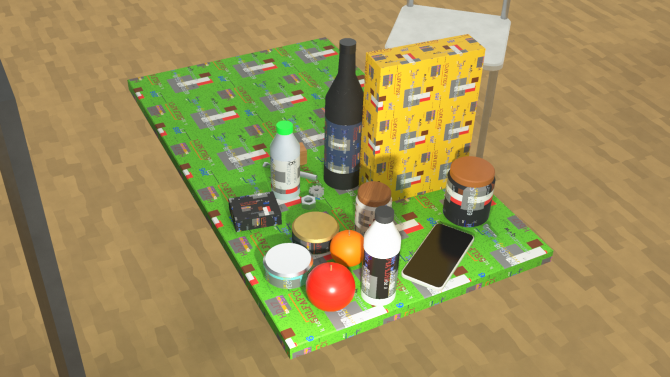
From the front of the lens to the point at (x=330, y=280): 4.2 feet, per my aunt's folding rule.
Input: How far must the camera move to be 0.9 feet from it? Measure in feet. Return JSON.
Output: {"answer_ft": 3.3}
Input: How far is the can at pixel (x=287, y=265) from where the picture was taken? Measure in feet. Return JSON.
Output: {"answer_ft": 4.5}
